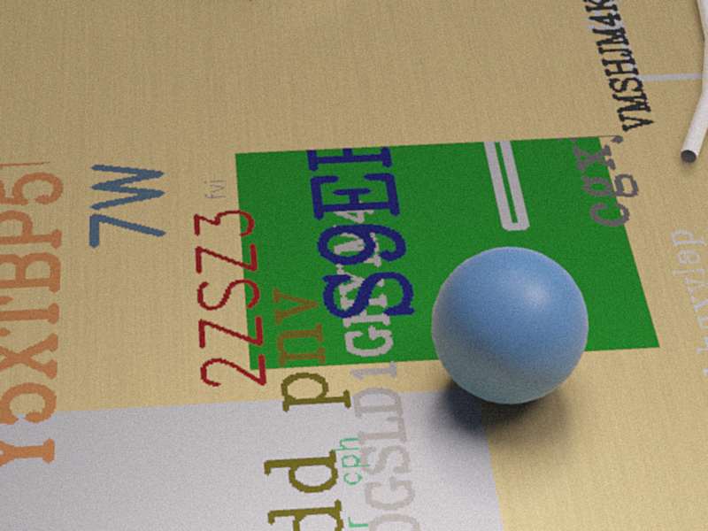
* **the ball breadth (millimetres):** 42
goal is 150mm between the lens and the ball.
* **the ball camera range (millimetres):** 518
